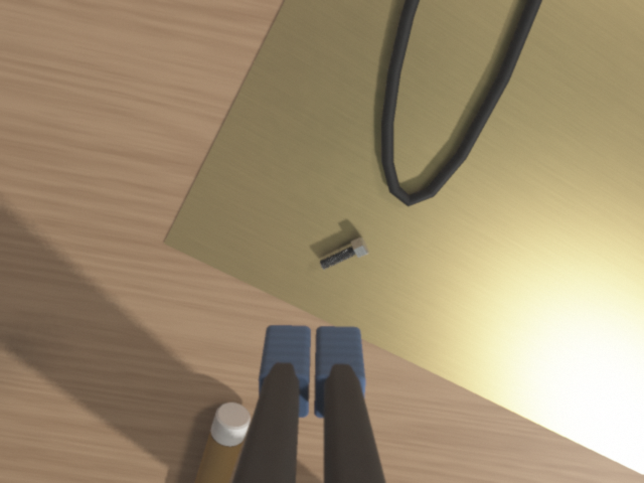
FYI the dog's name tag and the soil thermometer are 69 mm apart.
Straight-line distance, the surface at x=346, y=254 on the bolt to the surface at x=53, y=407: 183 mm.
